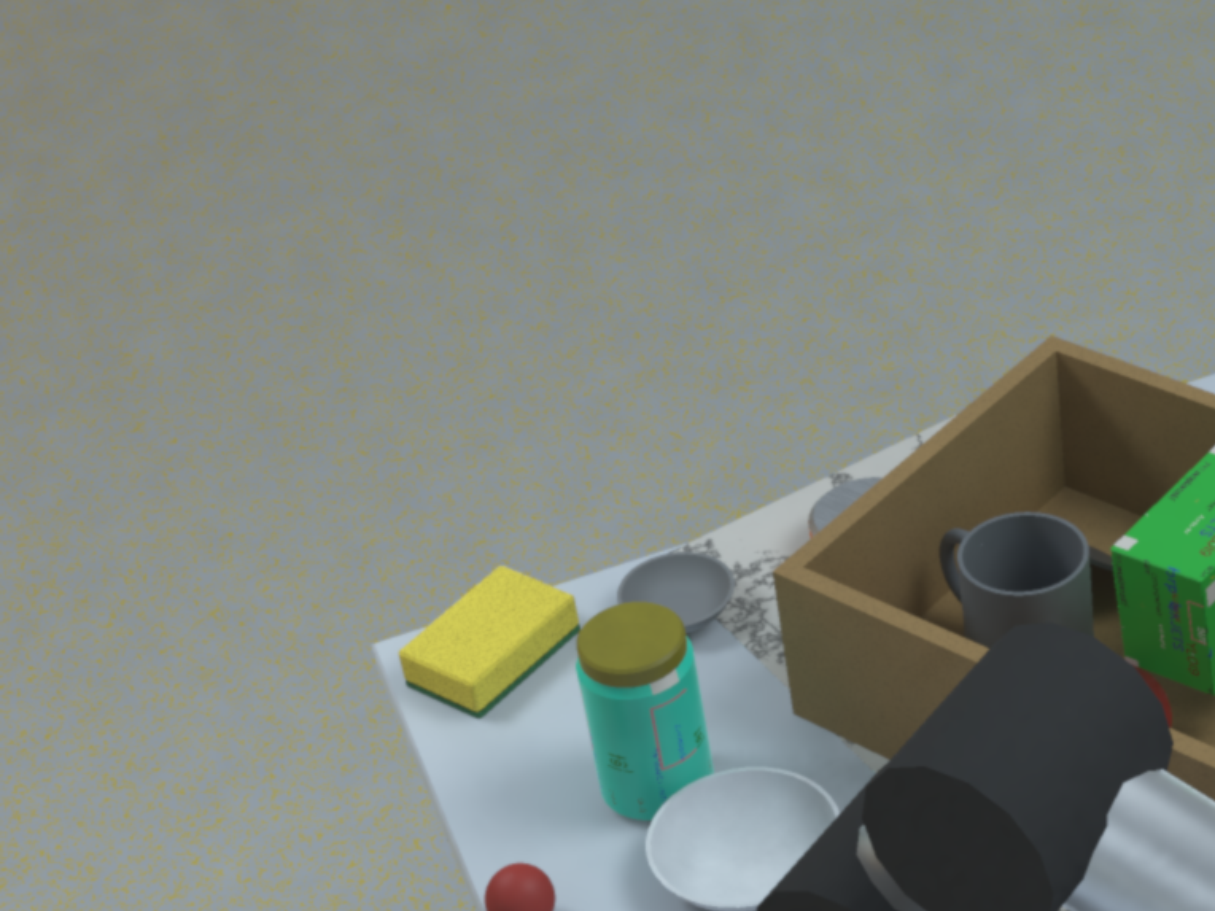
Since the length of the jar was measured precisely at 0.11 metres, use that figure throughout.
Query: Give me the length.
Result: 0.11 metres.
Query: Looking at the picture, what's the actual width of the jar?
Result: 0.06 metres.
